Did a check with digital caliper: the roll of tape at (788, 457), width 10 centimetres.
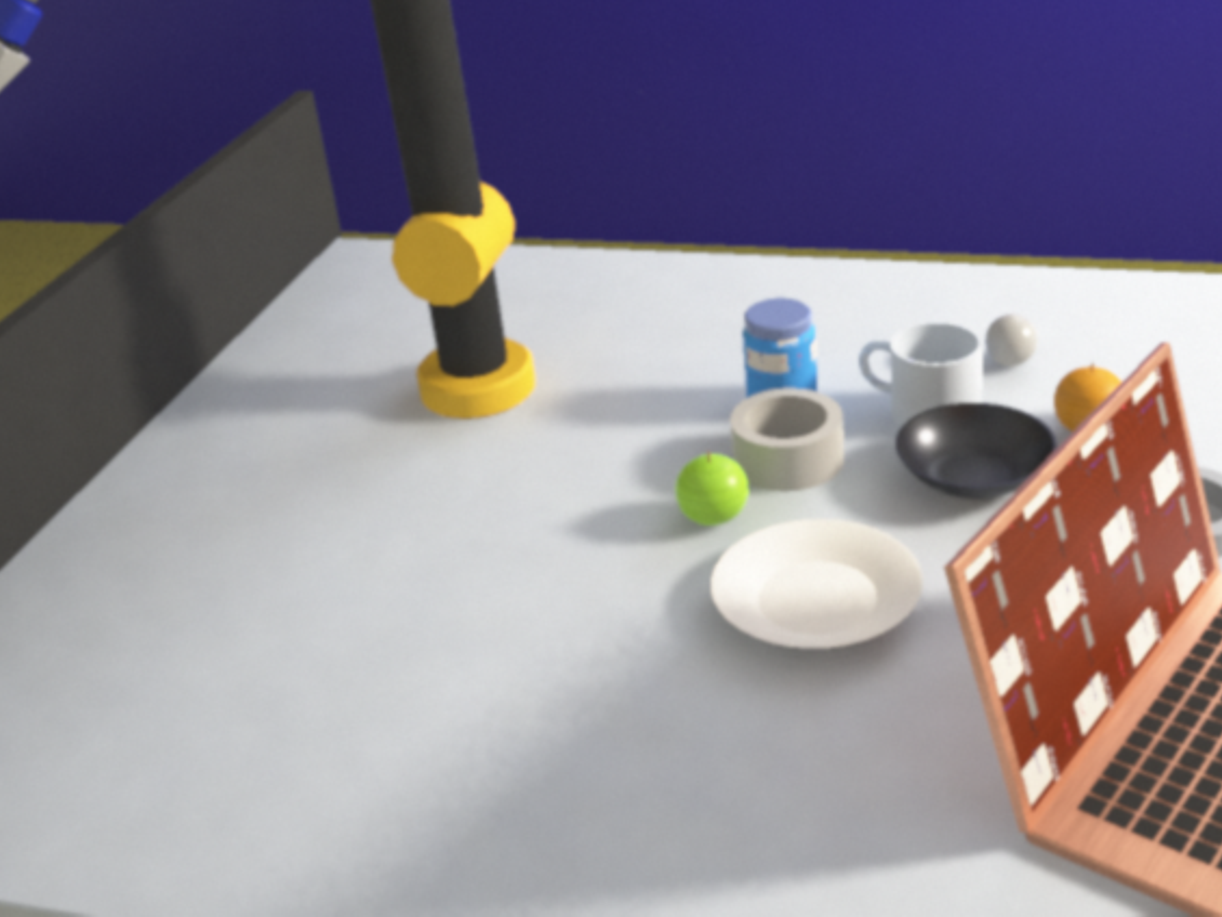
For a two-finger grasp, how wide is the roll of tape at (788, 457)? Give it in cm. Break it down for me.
Physical span ≈ 10.0 cm, as given
So the width is 10.0 cm.
